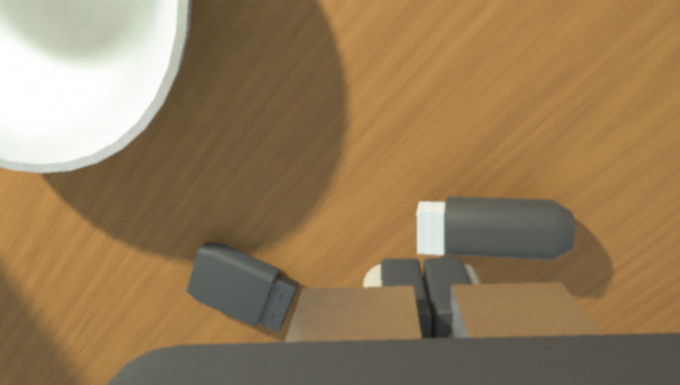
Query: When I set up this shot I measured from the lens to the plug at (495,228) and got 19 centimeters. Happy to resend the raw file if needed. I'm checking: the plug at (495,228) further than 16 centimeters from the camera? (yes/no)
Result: yes
